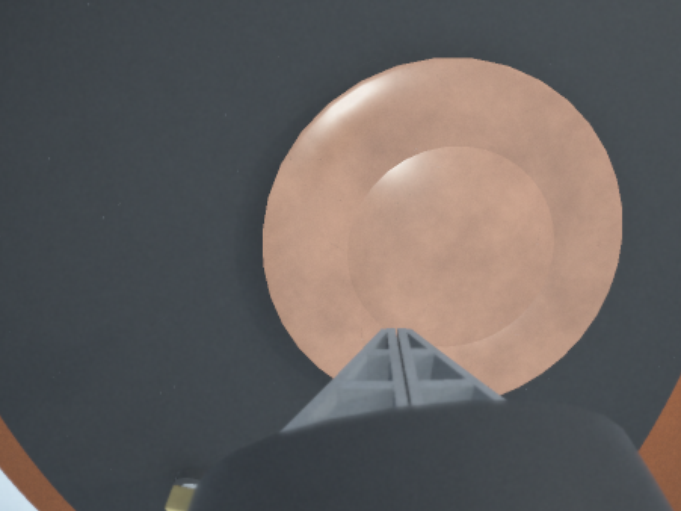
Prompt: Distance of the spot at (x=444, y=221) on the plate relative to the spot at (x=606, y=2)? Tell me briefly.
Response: Around 21.5 cm.

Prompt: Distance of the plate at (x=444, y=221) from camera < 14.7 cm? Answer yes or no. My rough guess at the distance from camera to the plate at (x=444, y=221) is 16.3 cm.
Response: no

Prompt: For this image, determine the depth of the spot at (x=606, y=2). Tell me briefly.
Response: Maybe 16.4 cm.

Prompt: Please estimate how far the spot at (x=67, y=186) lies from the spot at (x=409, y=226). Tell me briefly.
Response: 28.6 cm

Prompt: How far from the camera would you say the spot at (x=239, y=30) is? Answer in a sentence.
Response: It's about 20 cm away.

